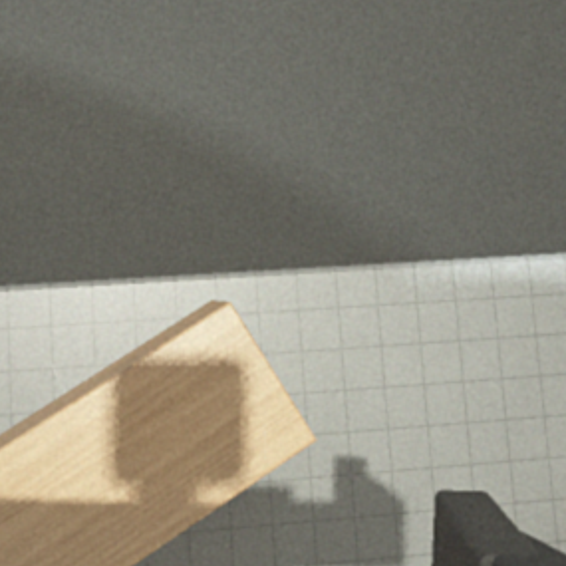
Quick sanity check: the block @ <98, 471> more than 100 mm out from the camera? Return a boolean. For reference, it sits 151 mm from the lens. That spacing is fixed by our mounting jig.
true
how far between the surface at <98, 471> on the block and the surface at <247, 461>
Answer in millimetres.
30
